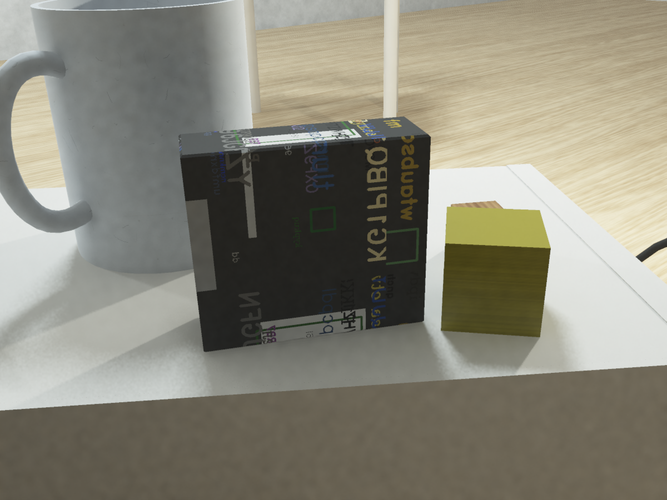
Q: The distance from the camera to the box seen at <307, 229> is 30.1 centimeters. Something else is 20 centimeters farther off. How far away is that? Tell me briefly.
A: That comes to 50.1 centimeters.
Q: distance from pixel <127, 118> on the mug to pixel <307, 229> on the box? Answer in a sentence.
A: The direct distance between pixel <127, 118> on the mug and pixel <307, 229> on the box works out to 12.4 centimeters.
